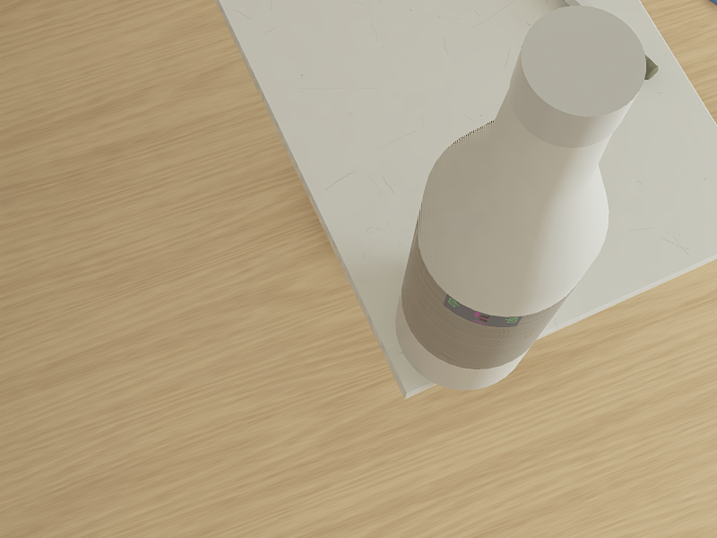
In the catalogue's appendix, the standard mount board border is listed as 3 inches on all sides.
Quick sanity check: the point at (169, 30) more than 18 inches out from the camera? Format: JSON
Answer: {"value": true}
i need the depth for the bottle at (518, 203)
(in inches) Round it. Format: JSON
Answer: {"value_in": 12}
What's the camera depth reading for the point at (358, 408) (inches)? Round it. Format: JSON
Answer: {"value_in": 23}
